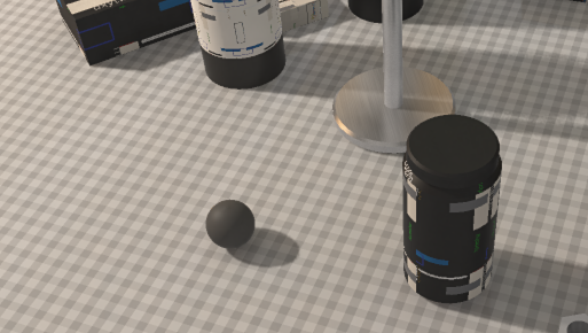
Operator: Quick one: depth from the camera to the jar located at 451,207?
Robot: The range from the camera to the jar located at 451,207 is 63.7cm.
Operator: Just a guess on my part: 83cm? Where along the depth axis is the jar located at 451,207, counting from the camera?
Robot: The distance between the lens and the jar located at 451,207 is 63.7cm.
